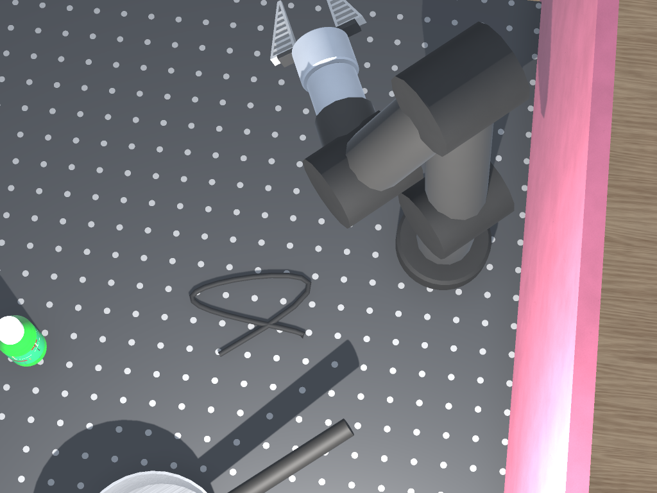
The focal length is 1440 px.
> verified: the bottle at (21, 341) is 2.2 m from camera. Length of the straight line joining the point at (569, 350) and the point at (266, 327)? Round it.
0.7 m.
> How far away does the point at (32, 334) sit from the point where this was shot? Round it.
2.2 m.
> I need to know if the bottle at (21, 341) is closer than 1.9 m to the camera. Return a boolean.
False
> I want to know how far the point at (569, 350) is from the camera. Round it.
1.8 m.
